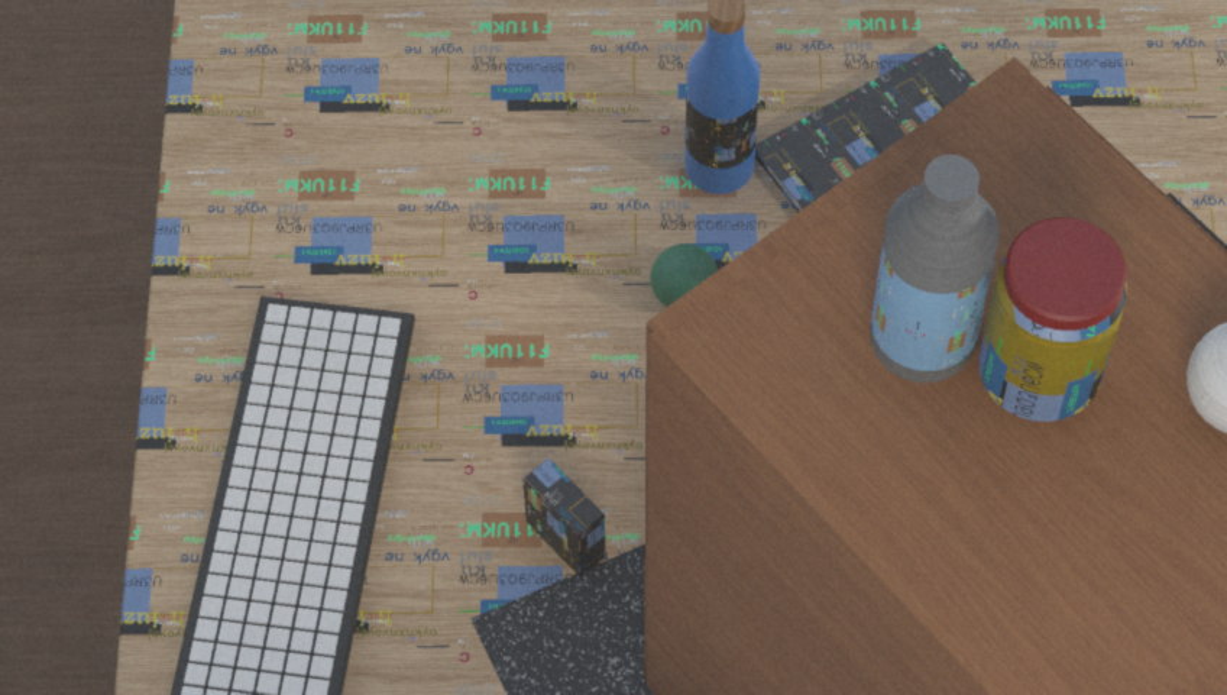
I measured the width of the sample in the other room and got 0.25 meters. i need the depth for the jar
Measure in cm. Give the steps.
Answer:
Real span ≈ 7.1 cm
Opposite edges: (991, 303), (1114, 334)
Span in the image = √((1114 − 991)² + (334 − 303)²) = 127 px
Focal length ≈ 2810 px
Depth = focal length × real span ÷ span in the image = 2810 × 7.1 ÷ 127 = 157.1 cm
